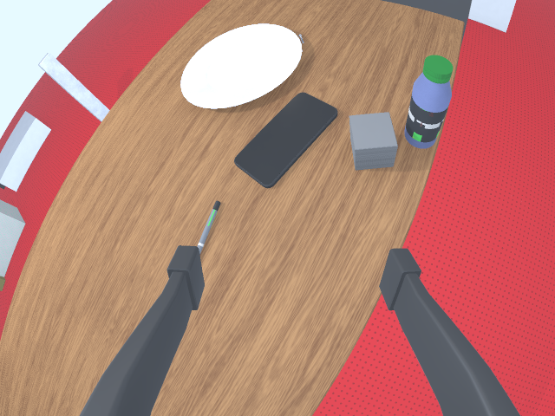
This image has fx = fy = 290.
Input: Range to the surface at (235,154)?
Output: ~397 mm
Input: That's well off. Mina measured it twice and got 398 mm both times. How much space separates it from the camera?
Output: 398 mm
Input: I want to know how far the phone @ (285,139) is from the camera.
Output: ~376 mm
